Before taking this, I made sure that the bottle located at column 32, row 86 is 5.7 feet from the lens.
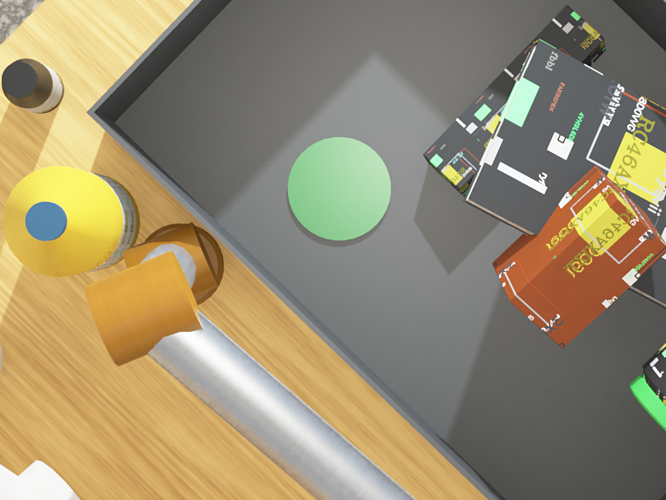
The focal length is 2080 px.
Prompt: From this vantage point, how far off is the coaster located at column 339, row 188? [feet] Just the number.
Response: 6.1

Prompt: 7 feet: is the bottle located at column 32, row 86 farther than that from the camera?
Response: No

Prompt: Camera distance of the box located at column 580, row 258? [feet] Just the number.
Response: 5.5

